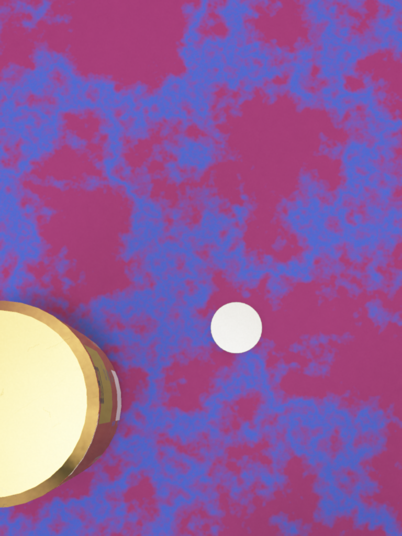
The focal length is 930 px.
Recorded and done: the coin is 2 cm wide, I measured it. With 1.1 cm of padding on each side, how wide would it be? That comes to 4.2 cm.
